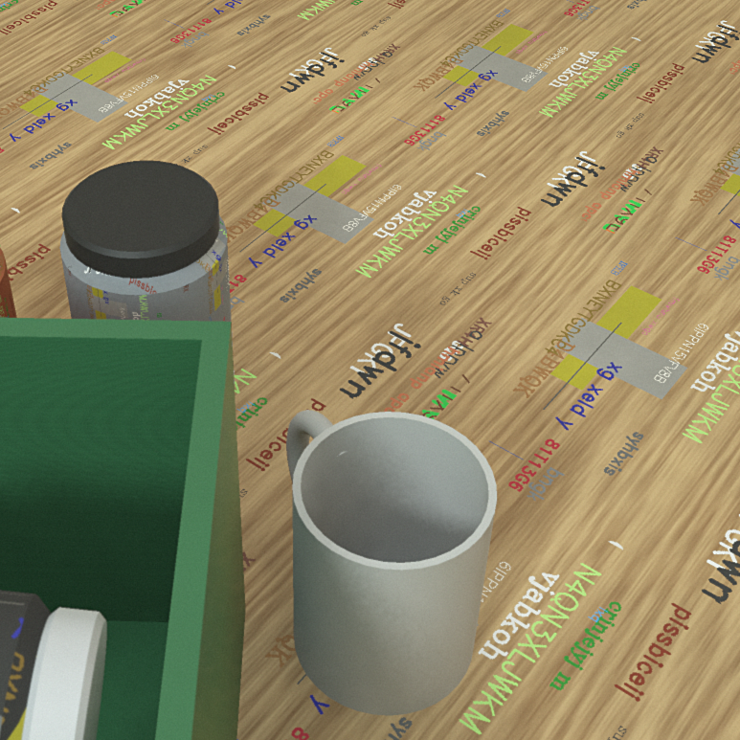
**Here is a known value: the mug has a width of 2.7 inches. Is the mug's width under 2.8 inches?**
yes

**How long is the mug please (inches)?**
4.5 inches

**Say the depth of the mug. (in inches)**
20.7 inches

